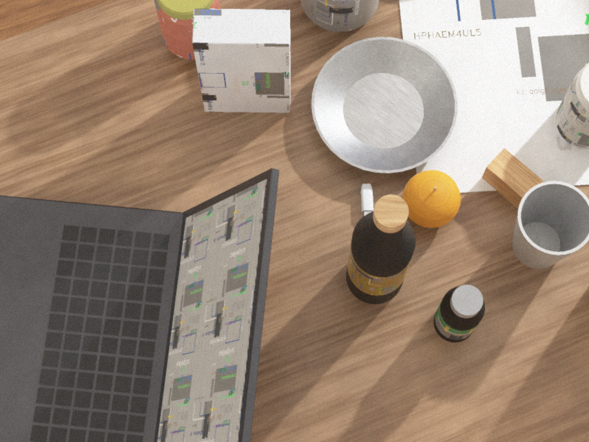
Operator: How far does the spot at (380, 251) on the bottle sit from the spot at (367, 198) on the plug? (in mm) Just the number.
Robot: 184
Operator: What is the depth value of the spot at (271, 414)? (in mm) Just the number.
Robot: 1245
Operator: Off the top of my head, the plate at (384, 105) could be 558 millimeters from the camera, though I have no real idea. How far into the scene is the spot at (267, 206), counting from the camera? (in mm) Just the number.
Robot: 1121
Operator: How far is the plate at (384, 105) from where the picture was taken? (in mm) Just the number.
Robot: 1335
